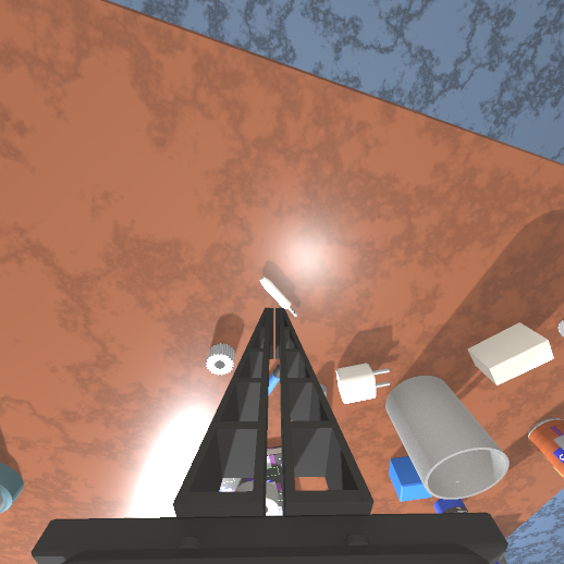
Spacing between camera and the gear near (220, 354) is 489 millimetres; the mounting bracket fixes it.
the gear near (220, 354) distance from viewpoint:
489 millimetres
